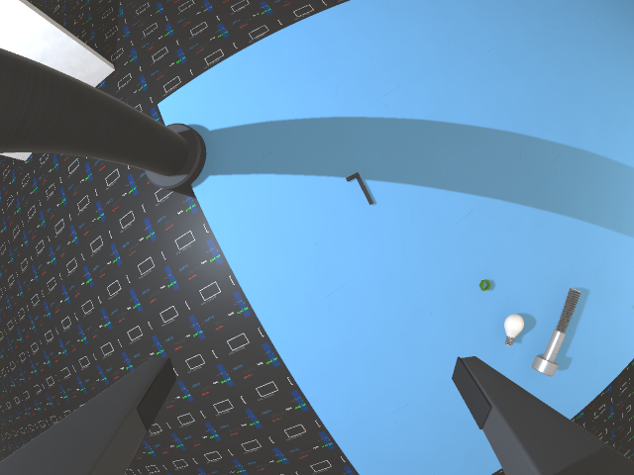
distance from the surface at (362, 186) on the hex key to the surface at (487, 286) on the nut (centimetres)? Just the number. 20.1
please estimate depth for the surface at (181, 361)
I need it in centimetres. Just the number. 102.7
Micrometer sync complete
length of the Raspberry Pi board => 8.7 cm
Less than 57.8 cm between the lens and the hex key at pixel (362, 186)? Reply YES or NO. YES
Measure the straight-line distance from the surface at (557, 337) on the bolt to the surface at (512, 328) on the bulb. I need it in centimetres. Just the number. 8.2
